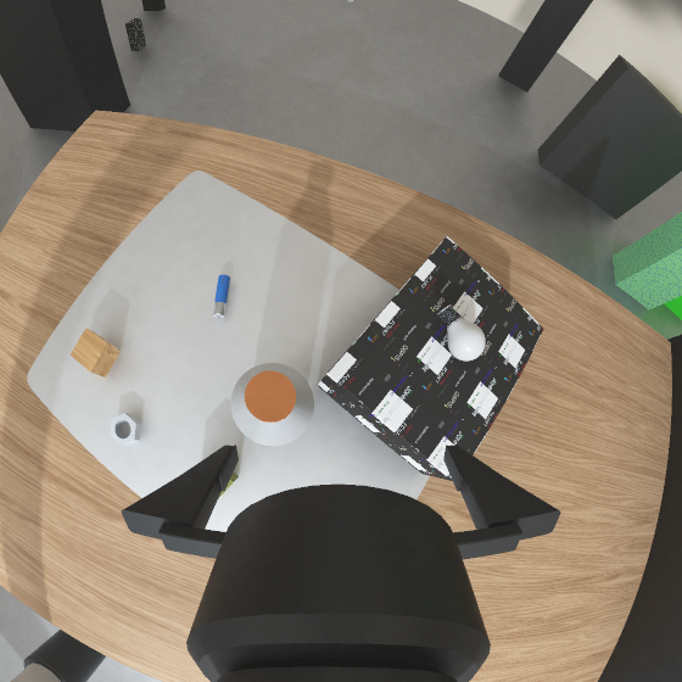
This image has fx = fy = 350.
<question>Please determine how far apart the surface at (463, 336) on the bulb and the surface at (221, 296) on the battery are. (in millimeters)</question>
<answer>265 mm.</answer>
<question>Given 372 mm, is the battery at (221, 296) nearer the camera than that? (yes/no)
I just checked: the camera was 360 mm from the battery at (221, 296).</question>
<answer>Yes.</answer>
